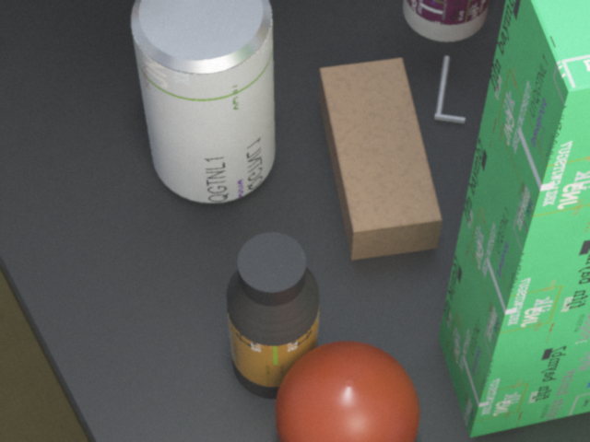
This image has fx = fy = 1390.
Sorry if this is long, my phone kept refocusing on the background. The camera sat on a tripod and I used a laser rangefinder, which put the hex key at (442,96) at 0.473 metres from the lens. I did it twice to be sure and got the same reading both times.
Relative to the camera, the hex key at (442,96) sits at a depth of 0.473 metres.
